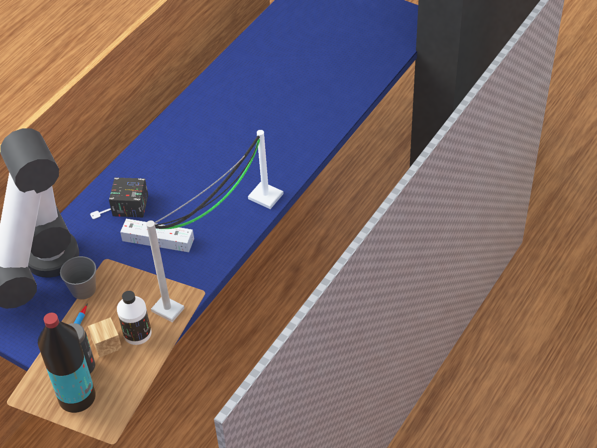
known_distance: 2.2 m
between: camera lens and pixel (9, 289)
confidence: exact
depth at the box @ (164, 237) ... 2.37 m
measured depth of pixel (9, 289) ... 2.2 m
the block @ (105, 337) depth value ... 2.19 m
